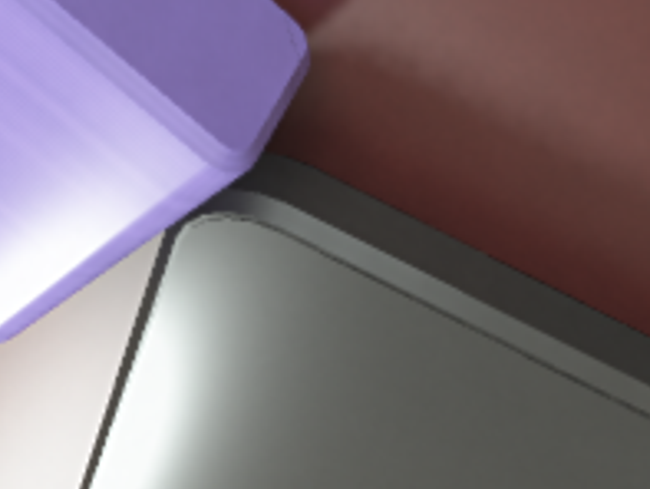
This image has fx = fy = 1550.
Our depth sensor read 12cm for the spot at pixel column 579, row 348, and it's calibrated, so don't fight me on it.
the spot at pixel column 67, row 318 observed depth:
15.5cm.
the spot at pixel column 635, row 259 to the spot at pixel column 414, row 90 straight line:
2.2cm.
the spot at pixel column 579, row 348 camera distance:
12cm.
